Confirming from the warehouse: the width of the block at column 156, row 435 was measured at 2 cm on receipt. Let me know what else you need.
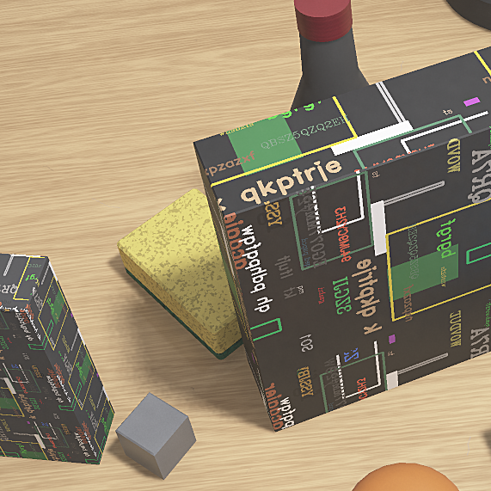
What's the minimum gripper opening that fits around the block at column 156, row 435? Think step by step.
True size = 2.0 cm (given)
No estimate is needed, so the answer is 2.0 cm.
